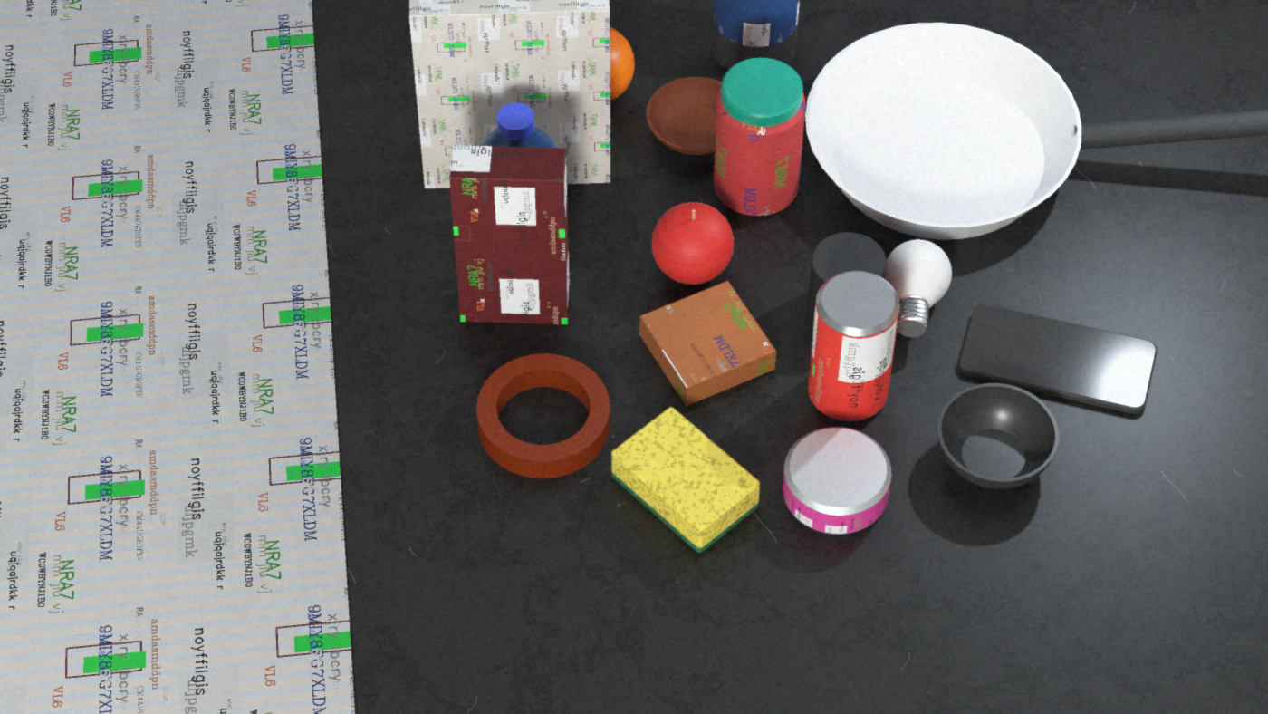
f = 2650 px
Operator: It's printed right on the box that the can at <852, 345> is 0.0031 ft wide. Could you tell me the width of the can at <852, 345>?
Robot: Roughly 0.2 ft. The 0.0031 ft figure must have the wrong number or unit.
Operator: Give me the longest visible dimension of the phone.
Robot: 0.5 ft
